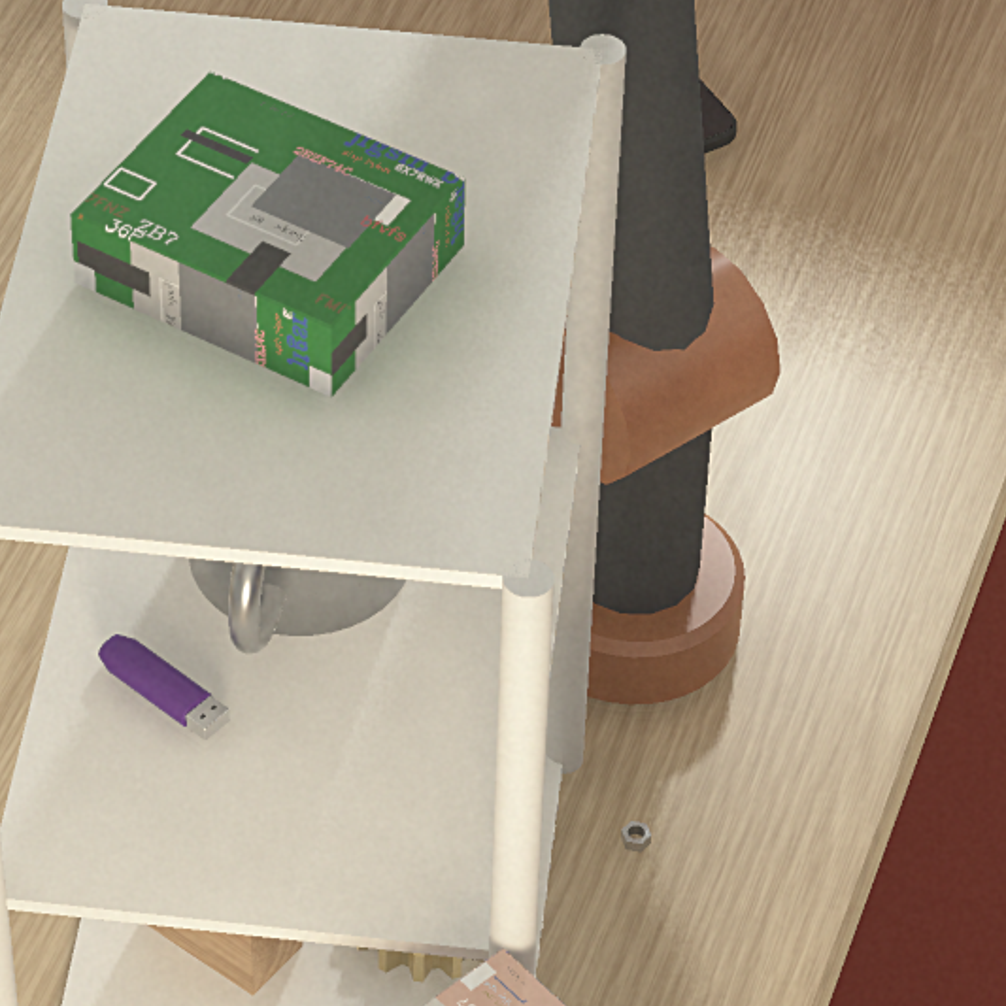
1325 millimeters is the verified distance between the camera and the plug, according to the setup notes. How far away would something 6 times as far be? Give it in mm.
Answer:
7950 millimeters.
